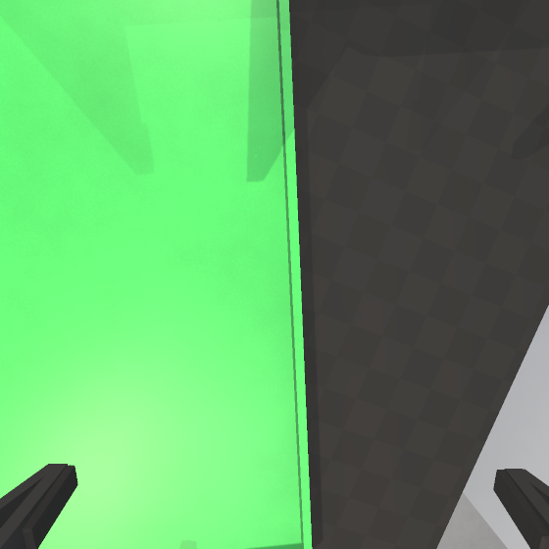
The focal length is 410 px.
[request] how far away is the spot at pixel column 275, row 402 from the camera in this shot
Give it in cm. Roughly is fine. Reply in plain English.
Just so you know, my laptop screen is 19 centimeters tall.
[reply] The depth of the spot at pixel column 275, row 402 is 20 centimeters.
